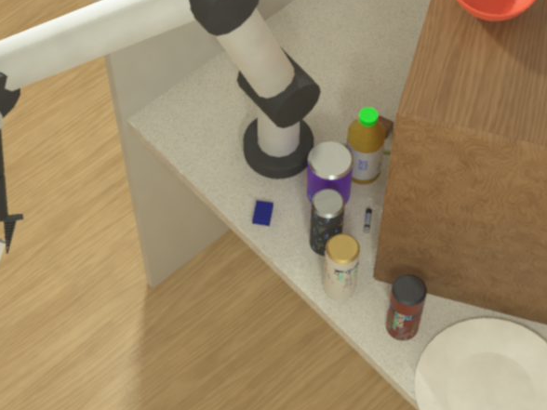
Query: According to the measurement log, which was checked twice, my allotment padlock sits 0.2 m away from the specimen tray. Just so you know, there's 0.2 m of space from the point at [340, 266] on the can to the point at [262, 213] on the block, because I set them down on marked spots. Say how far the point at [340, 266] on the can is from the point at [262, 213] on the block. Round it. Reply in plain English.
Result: I get 0.2 m.
